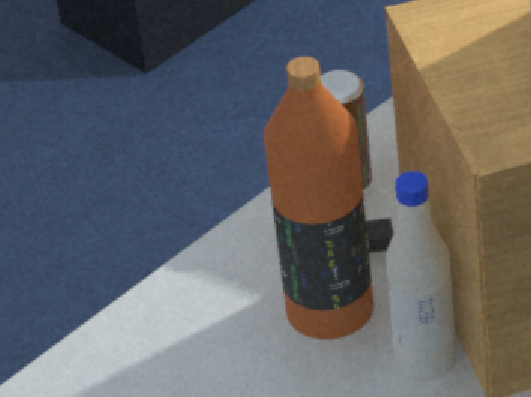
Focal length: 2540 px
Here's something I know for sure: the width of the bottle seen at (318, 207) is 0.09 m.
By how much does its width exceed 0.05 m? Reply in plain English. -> That would be 0.04 m.
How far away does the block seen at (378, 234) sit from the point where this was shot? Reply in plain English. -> The camera is 2.72 m from the block seen at (378, 234).
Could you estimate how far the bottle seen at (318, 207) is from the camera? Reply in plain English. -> Depth: 2.52 m.
